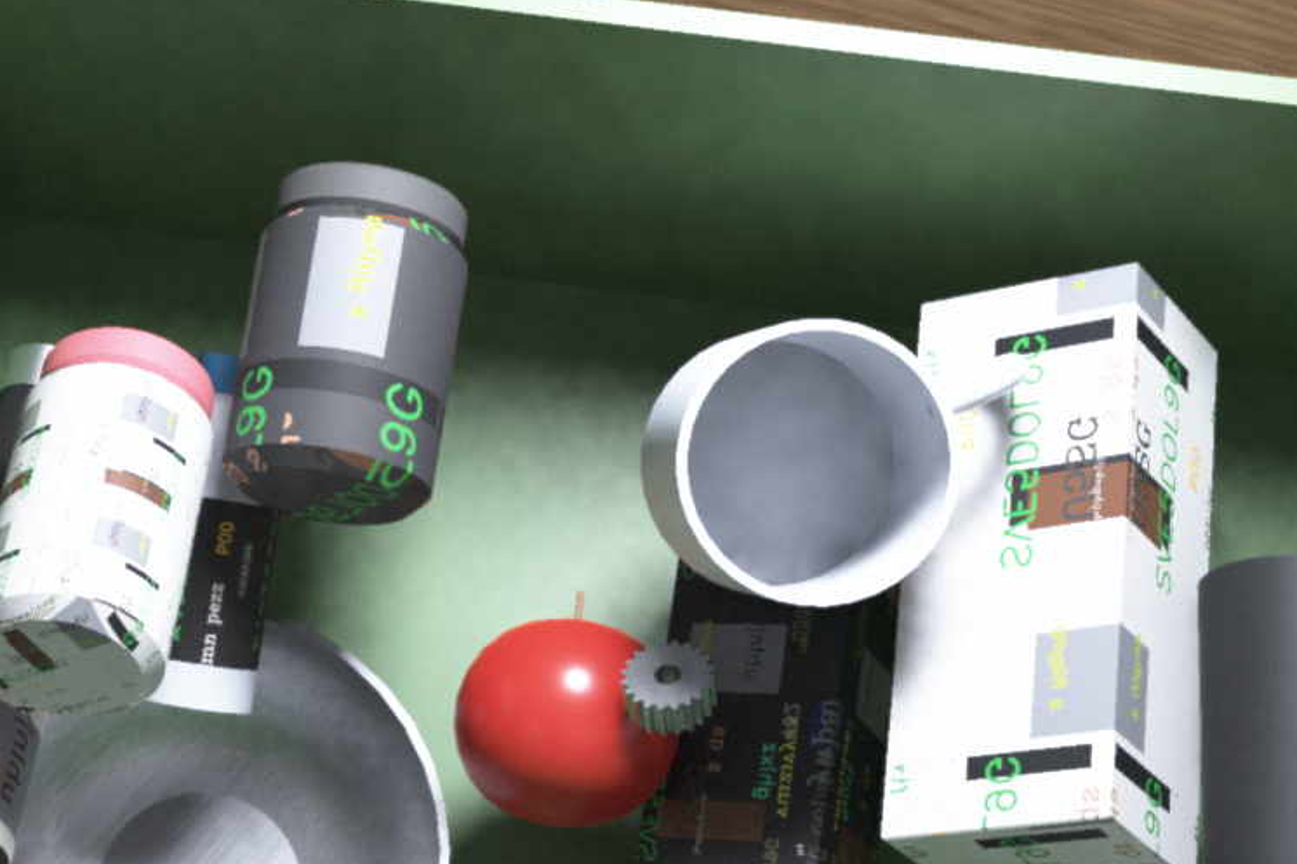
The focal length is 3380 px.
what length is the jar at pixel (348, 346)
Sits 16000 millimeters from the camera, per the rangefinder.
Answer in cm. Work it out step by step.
16000 millimeters can't be right, so I'll go by the picture.
Depth: about 112.4 cm
Edges: (319, 521), (378, 166)
Size in the image = sqrt((378 - 319)^2 + (521 - 166)^2) = 360 px
Actual size = depth * size in the image / focal length = 112.4 * 360 / 3380 = 12.0 cm
